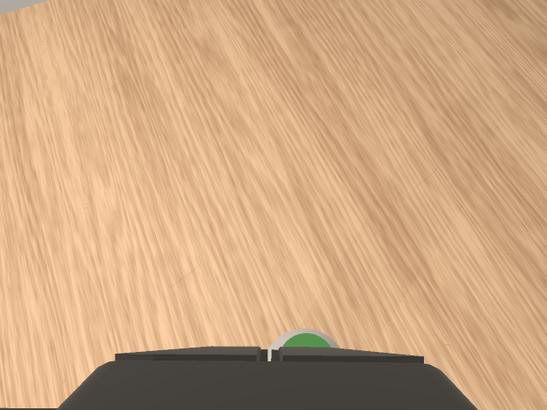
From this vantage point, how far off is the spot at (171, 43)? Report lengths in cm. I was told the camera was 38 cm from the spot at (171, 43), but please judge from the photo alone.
52

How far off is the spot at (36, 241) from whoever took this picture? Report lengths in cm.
41

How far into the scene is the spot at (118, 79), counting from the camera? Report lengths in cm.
50

